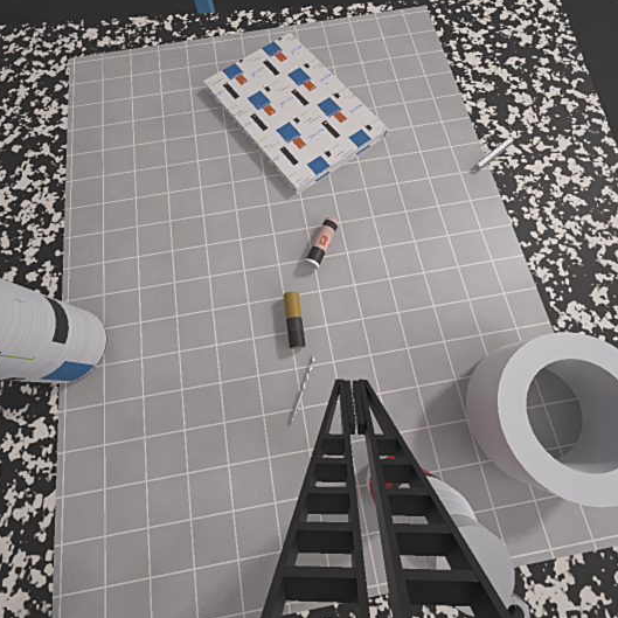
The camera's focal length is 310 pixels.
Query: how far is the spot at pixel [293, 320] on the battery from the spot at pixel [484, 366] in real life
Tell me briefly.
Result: Looks like 16.3 centimeters.
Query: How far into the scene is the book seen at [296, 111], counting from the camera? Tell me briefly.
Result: 33.9 centimeters or so.
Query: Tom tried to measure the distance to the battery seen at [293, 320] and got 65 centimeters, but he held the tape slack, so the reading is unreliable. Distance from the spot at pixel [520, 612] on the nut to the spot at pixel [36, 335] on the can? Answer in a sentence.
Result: My estimate is 38.8 centimeters.
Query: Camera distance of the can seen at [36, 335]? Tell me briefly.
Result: Around 21.1 centimeters.
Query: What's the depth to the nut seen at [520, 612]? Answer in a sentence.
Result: I'd estimate 22.1 centimeters.
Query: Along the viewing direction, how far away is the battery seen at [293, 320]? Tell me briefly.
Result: Close to 27.3 centimeters.
